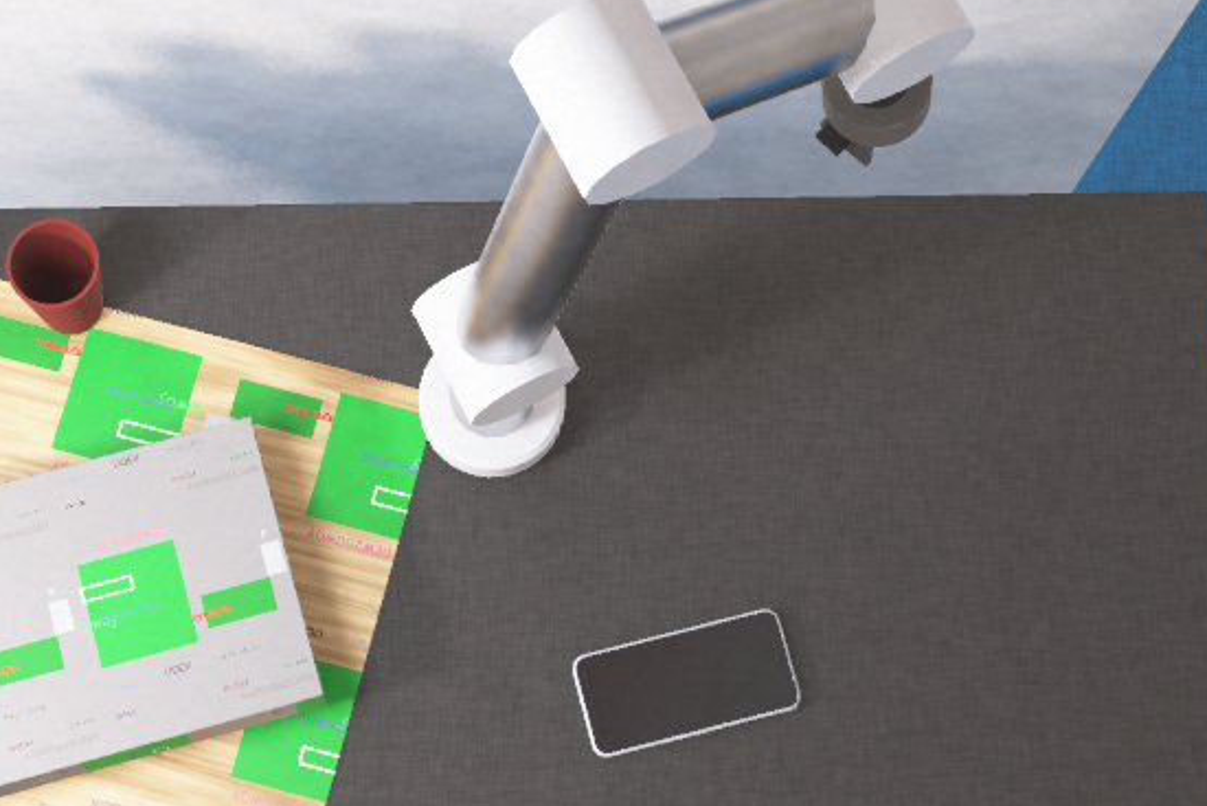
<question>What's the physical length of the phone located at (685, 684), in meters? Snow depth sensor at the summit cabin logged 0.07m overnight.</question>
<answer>Approximately 0.15m.</answer>
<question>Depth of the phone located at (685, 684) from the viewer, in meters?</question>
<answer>Somewhere near 2.11m.</answer>
